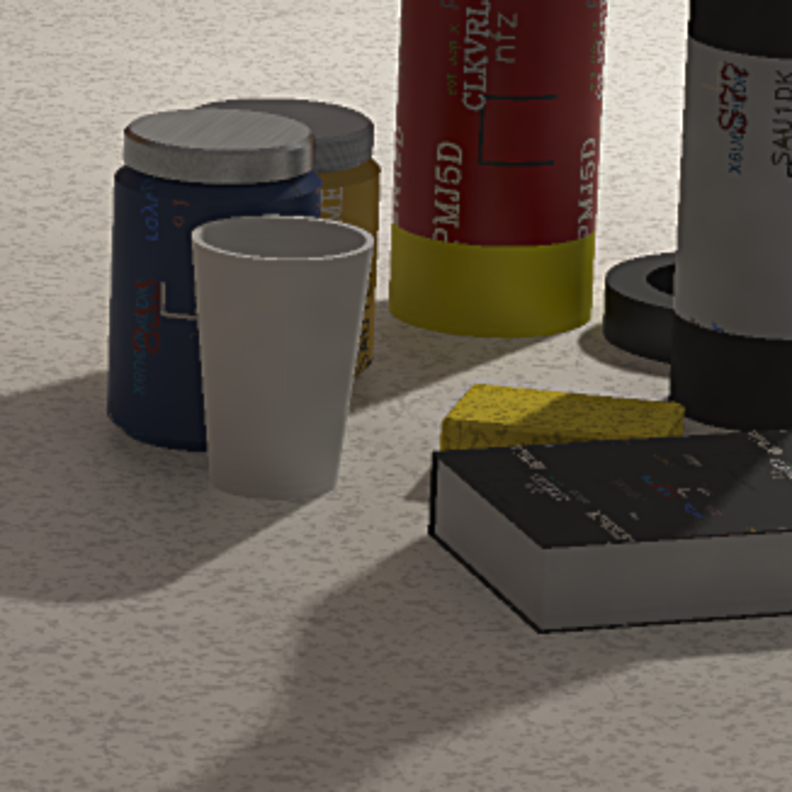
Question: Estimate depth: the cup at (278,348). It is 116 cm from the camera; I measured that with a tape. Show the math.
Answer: Distance = 116.0 cm (given)
Answer: 116.0 cm
